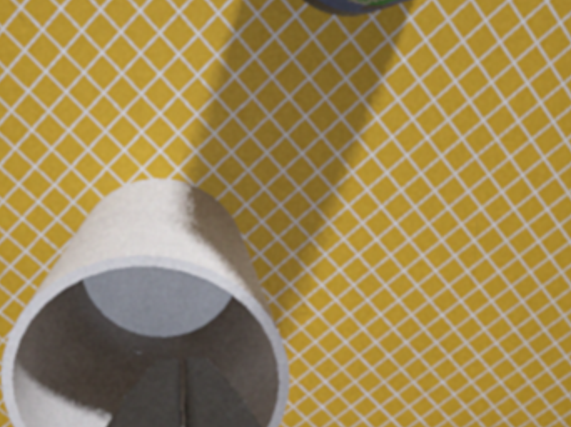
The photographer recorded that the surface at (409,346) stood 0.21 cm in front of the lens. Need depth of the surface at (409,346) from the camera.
I think there's been a mix-up: it looks like 27.9 cm, not 0.21 cm.

